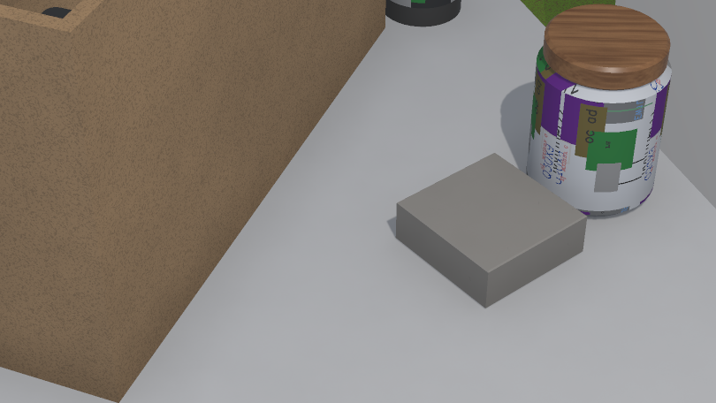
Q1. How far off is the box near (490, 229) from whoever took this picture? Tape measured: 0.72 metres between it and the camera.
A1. The depth is 0.72 metres.

